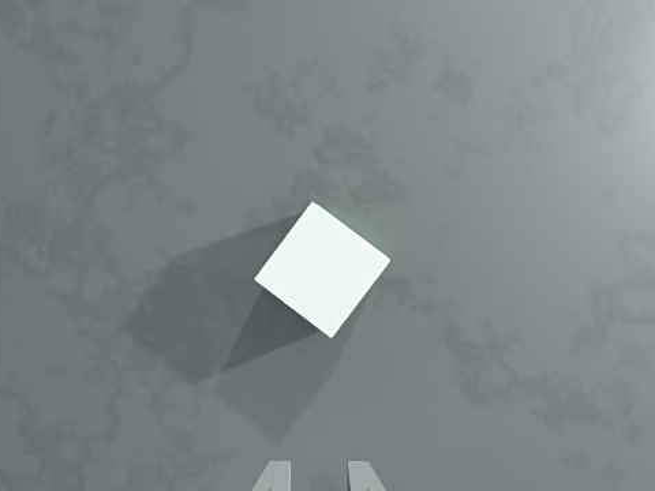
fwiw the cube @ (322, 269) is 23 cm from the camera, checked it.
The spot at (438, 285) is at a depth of 26.2 cm.
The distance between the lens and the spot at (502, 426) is 26.1 cm.
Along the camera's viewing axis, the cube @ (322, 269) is 23 cm out.
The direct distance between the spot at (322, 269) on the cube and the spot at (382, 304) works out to 4.4 cm.
